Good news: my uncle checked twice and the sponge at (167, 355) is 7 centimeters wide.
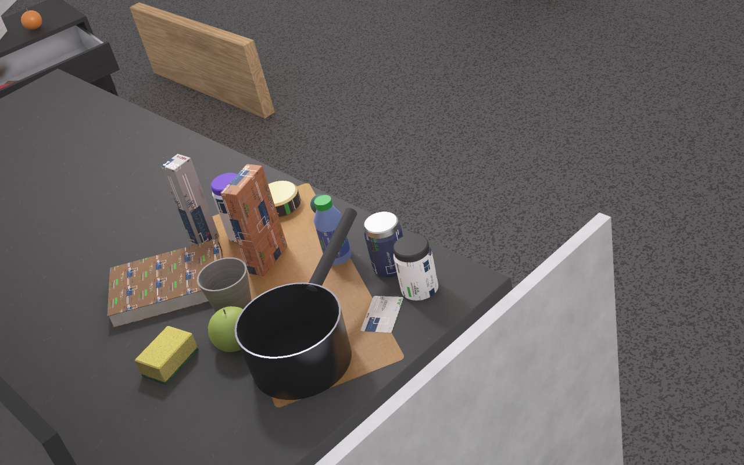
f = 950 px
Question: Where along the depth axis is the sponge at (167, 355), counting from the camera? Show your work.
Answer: Real size ≈ 7.0 cm (given)
Opposite edges: (153, 341), (181, 368)
Size in pixels = √((181 − 153)² + (368 − 341)²) = 39 px
Distance from the camera = focal length × real size / size in pixels = 950 × 7.0 / 39 = 170.5 cm
